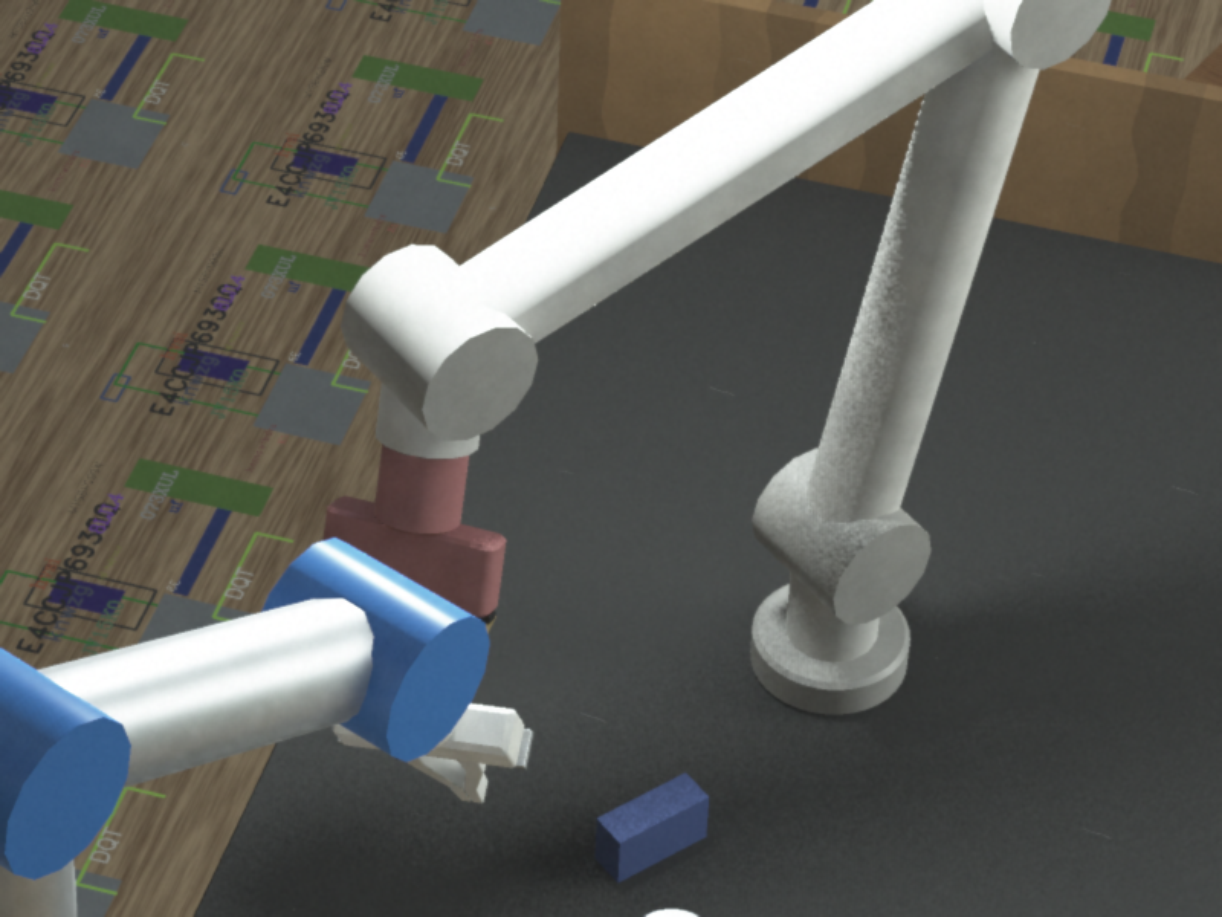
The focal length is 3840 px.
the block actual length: 9cm
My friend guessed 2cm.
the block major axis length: 9cm
